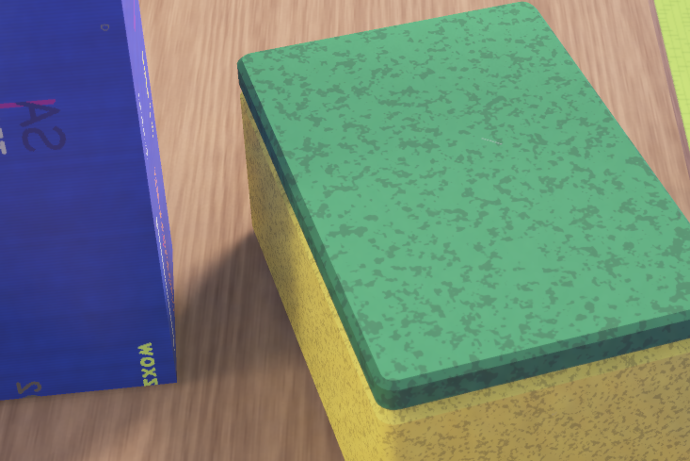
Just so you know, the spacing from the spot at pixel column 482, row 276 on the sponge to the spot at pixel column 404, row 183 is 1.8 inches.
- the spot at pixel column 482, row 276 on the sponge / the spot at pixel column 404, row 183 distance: 1.8 inches
